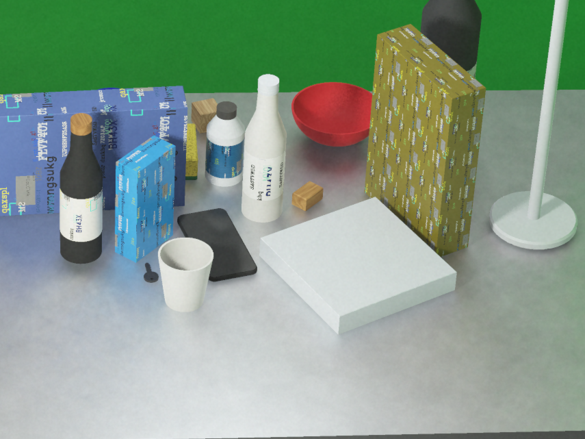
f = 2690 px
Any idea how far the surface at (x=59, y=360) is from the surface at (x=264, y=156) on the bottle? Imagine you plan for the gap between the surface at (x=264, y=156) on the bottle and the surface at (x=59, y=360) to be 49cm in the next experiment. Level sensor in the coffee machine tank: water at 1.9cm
44cm
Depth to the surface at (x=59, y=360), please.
367cm
